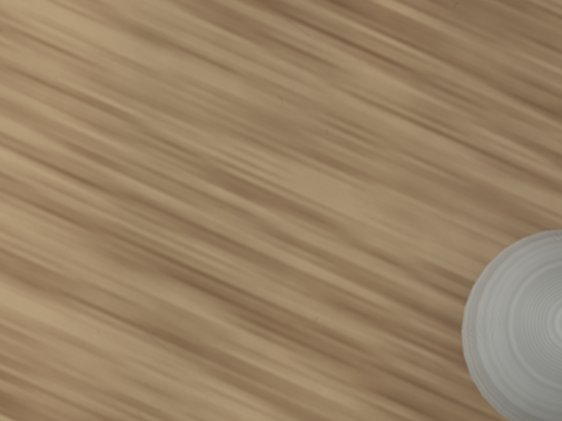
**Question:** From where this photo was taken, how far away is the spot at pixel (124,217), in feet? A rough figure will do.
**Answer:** about 5 ft

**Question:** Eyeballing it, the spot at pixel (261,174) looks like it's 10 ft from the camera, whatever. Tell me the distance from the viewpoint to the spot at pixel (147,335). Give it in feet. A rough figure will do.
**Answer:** about 5 ft

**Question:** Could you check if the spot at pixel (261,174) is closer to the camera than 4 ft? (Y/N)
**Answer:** N

